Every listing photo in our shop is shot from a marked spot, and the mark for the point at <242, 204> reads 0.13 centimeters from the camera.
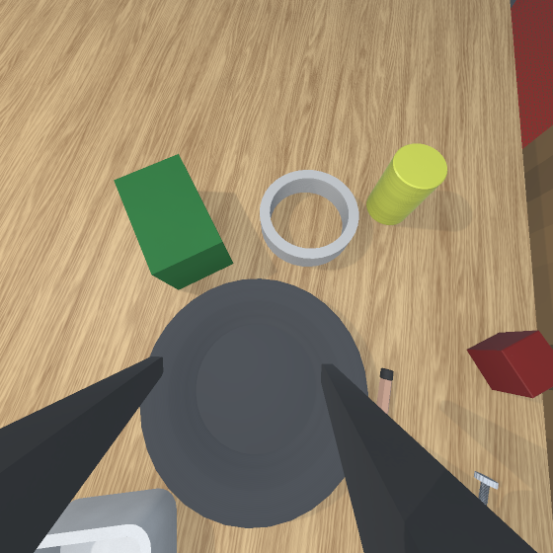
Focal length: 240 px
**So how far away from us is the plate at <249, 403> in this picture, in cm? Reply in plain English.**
Approximately 20.8 centimeters.

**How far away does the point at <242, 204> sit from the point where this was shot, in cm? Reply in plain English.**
About 26.4 centimeters, going by the photo. Is 0.13 centimeters a typo?

